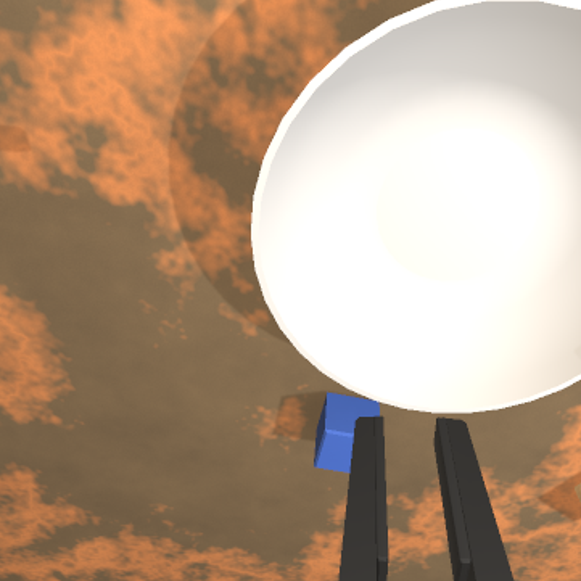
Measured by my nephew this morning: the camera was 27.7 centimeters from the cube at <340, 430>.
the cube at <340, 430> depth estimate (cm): 27.7
